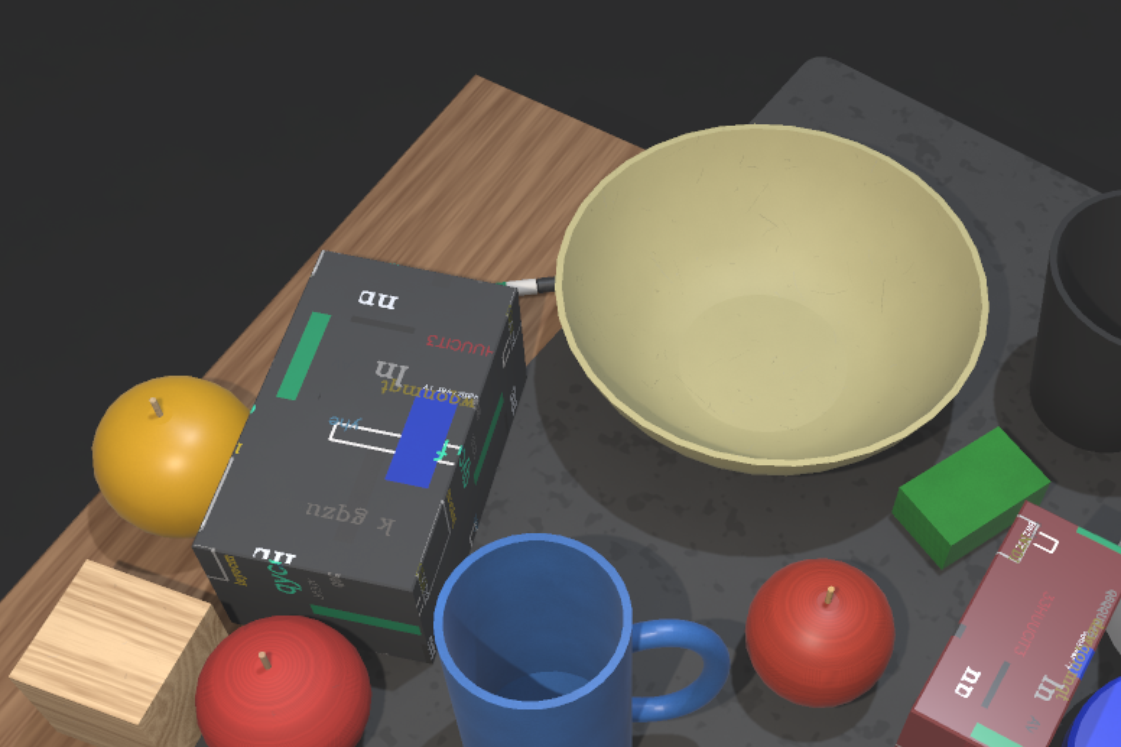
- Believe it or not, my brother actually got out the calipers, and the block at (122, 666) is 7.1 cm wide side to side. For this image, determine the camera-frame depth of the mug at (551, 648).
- Roughly 68.6 cm
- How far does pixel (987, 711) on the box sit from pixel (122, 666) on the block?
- Roughly 37.8 cm
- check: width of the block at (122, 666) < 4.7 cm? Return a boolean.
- False
